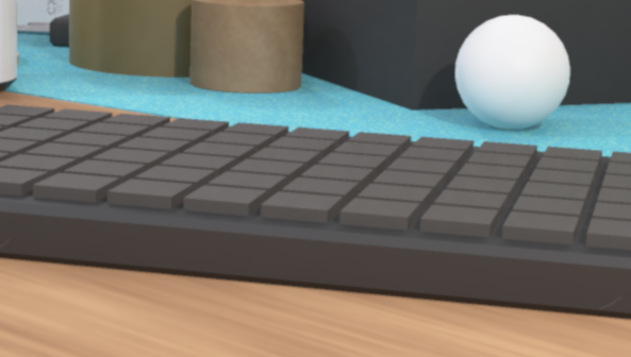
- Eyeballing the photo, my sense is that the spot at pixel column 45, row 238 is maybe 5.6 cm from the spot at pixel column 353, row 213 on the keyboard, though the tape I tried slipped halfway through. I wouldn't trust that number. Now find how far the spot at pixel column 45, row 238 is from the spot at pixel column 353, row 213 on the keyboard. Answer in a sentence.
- Measured point to point, the spot at pixel column 353, row 213 on the keyboard and the spot at pixel column 45, row 238 are 7.3 cm apart.
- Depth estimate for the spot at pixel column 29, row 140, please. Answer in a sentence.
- The distance from the camera to the spot at pixel column 29, row 140 is 44.1 cm.
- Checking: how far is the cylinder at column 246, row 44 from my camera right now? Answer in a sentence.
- Measured from the camera, the cylinder at column 246, row 44 is 65 cm away.
